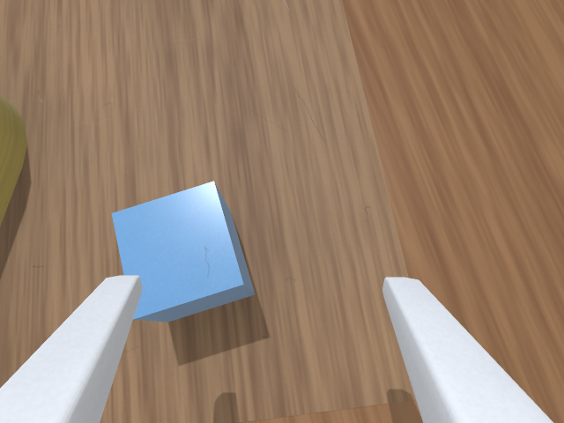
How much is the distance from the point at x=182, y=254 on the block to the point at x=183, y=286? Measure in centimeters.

approximately 1 cm

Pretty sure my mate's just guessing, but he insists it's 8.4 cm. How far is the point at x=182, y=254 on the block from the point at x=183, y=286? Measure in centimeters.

approximately 1 cm

